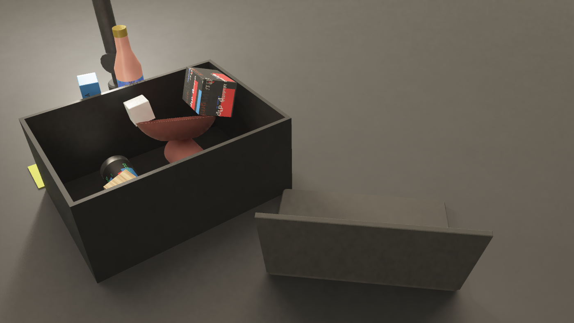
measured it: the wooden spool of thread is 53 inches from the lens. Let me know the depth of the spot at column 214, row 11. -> 71.2 inches
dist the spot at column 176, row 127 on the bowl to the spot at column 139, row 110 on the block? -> 5 inches
